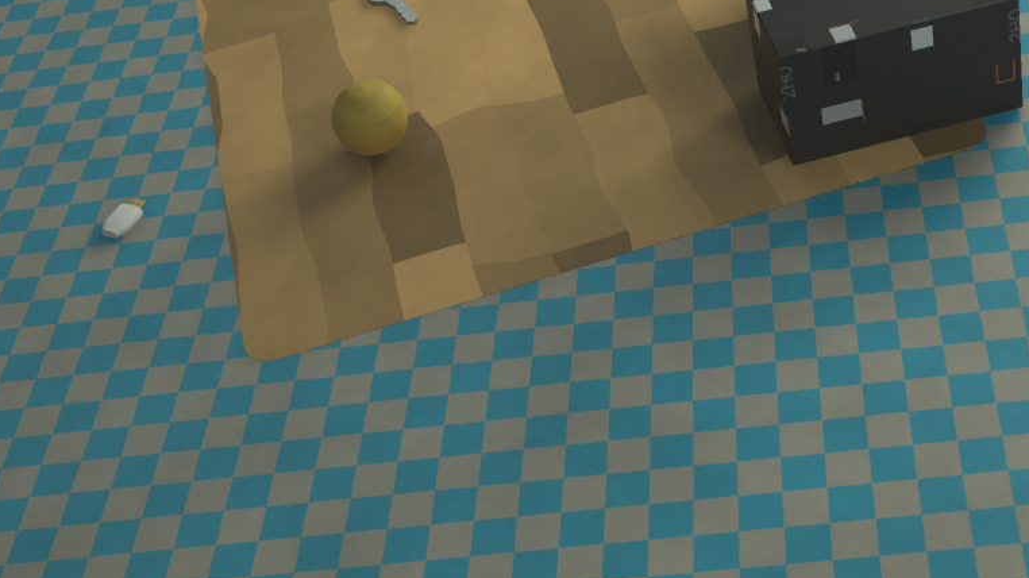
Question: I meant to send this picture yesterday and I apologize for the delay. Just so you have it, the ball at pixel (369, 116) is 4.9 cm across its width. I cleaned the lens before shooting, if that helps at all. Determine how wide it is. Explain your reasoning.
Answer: True size = 4.9 cm (given)
So the width is 4.9 cm.
